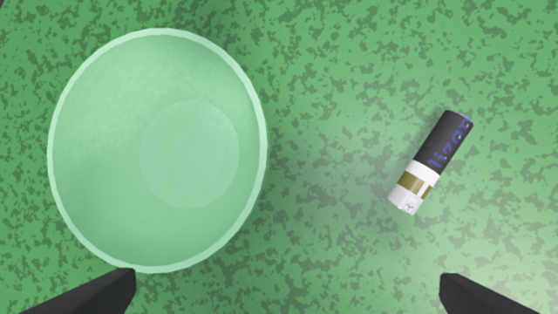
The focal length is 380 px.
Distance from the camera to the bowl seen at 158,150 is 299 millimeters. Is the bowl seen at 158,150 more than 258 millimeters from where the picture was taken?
Yes.
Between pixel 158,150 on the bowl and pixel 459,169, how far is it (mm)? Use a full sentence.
A string stretched from pixel 158,150 on the bowl to pixel 459,169 would measure 219 millimeters.
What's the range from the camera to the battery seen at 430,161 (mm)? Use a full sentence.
The distance between the lens and the battery seen at 430,161 is 238 millimeters.
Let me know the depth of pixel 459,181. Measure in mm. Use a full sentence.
The distance from the camera to pixel 459,181 is 252 millimeters.
